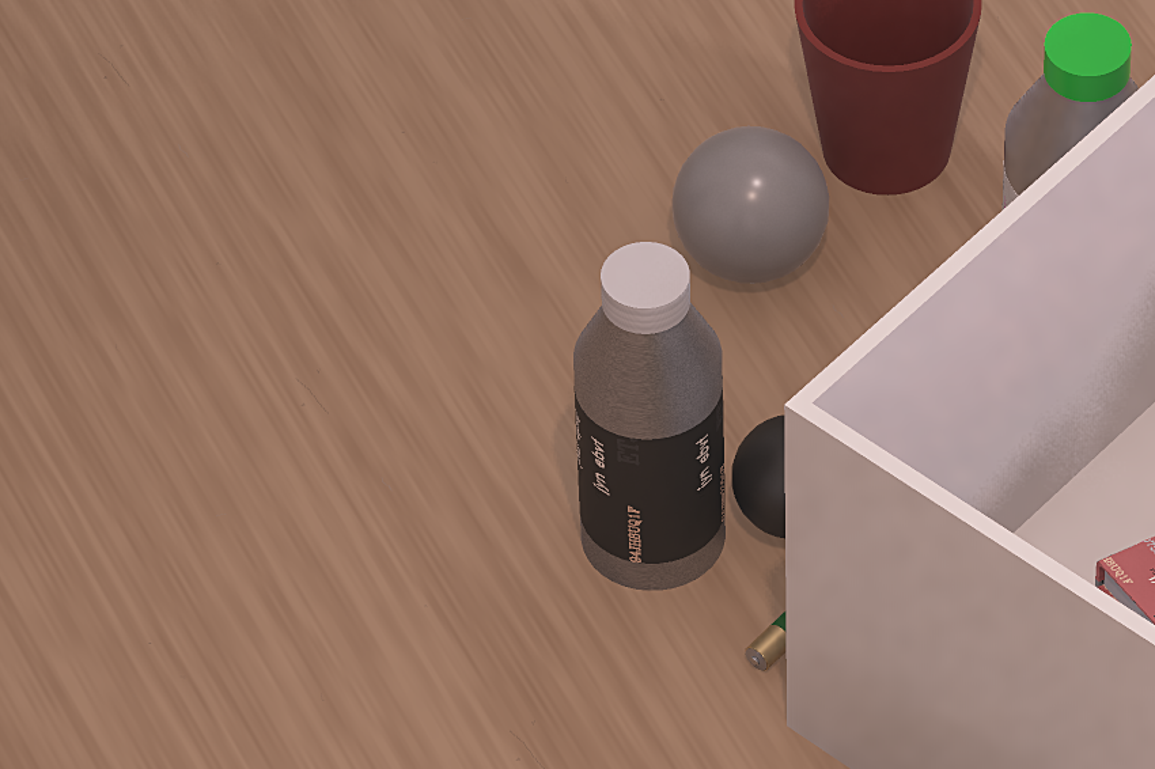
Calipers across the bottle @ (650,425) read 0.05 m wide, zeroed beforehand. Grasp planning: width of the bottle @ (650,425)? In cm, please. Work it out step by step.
True span = 5.0 cm (as stated)
So the width is 5.0 cm.
